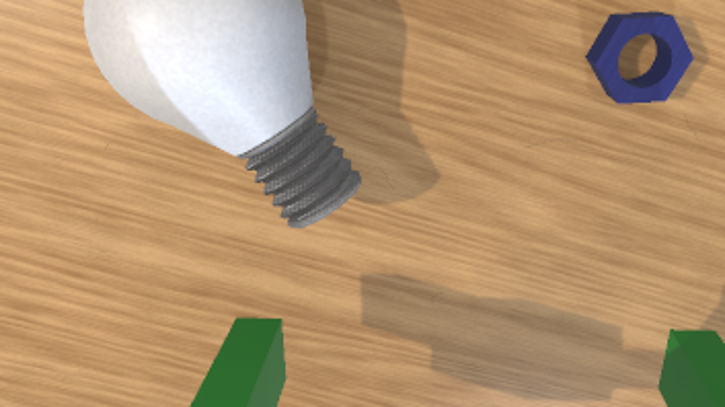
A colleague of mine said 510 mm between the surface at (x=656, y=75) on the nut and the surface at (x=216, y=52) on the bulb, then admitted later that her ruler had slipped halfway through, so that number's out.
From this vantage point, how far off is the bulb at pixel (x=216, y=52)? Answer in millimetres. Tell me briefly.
Somewhere near 94 mm.
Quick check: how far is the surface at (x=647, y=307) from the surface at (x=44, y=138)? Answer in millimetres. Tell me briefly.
About 140 mm, straight-line.
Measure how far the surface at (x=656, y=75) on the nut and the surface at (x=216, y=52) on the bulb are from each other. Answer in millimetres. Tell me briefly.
~82 mm
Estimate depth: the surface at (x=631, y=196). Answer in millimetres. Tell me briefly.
Approximately 131 mm.
